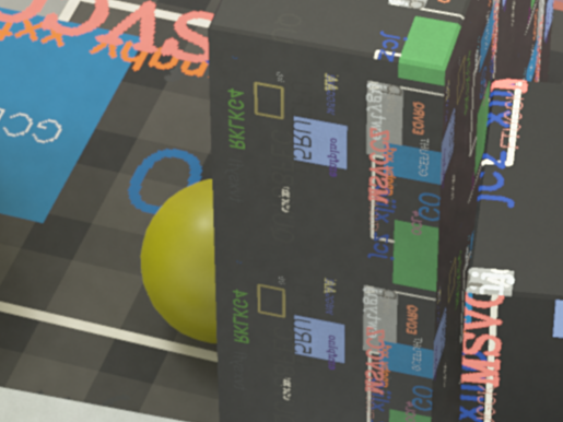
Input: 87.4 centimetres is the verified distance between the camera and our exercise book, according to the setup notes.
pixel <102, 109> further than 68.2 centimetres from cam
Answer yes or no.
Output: Yes.
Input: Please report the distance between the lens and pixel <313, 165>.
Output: Approximately 76.2 centimetres.
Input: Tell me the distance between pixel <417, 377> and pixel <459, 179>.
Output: Approximately 5.6 centimetres.
